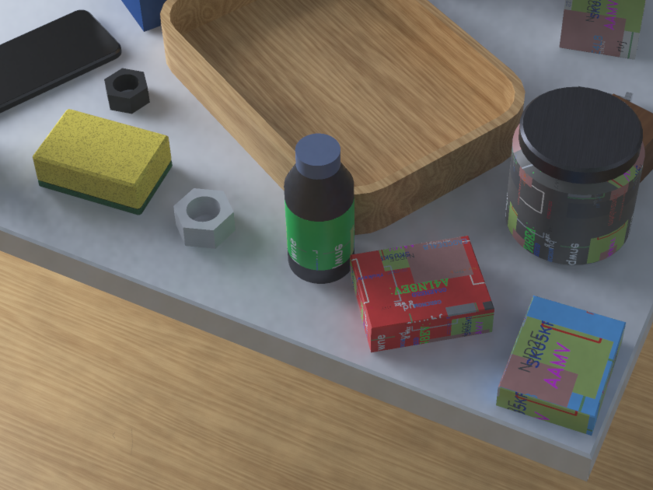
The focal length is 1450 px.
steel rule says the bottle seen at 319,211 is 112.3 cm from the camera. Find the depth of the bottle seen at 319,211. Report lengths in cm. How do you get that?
Depth ~ 112.3 cm (your figure)
There's nothing to calculate: the depth is 112.3 cm.
